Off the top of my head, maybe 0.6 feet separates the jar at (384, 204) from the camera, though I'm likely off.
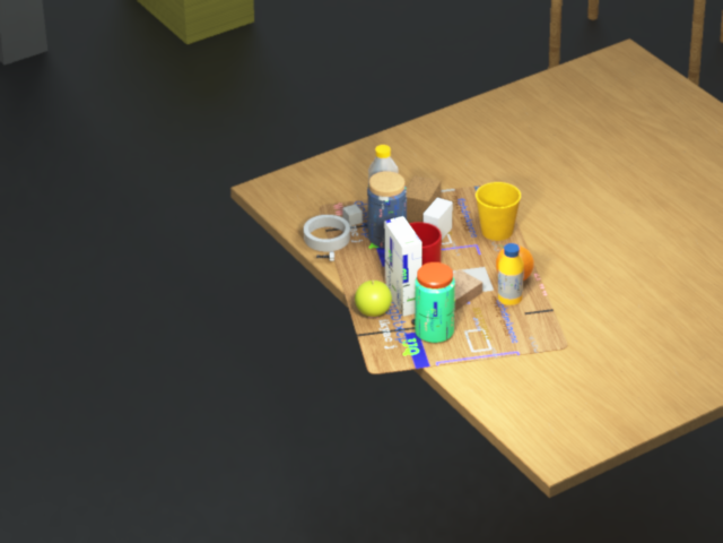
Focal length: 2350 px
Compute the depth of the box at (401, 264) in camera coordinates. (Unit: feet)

14.7

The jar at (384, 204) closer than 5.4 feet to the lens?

Nope

